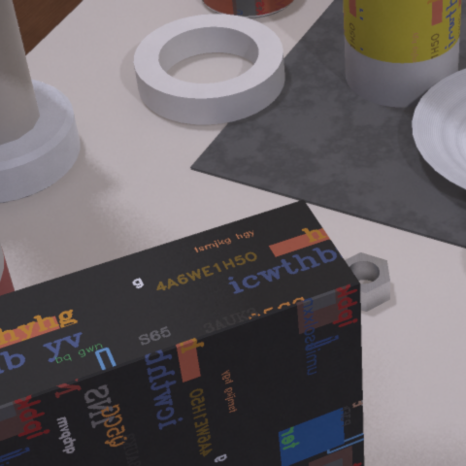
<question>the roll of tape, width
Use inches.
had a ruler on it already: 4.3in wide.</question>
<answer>4.3in.</answer>
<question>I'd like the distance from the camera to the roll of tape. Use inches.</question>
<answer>Roughly 34.3in.</answer>
